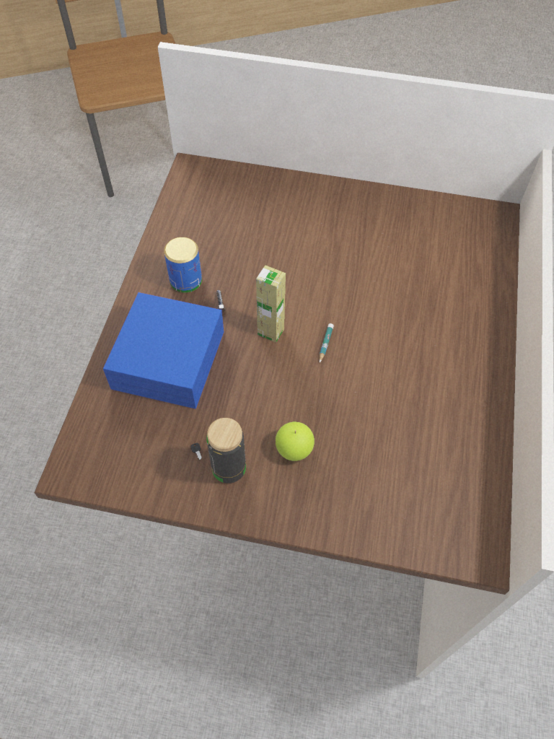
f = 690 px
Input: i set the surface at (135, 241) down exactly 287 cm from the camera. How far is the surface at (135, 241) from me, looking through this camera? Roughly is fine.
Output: 287 cm
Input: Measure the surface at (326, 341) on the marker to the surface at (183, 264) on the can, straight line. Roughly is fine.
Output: 35 cm
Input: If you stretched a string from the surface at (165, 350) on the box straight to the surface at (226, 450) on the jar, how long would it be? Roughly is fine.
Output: 29 cm
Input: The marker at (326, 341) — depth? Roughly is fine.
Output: 148 cm
